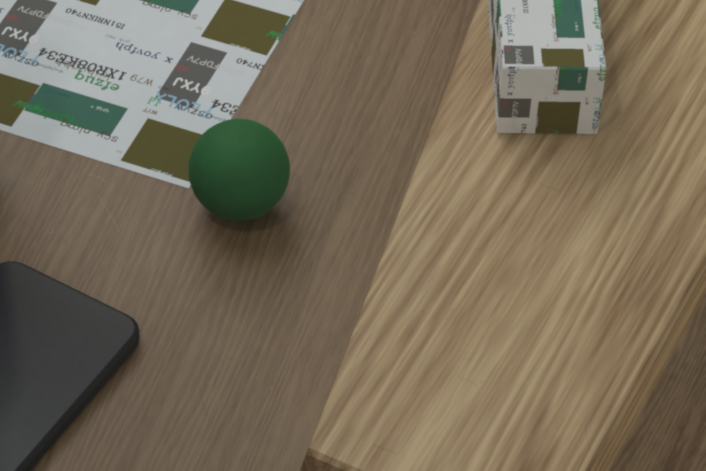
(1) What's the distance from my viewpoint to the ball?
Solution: 39.5 inches
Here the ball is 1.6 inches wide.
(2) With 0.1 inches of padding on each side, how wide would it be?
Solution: 1.8 inches
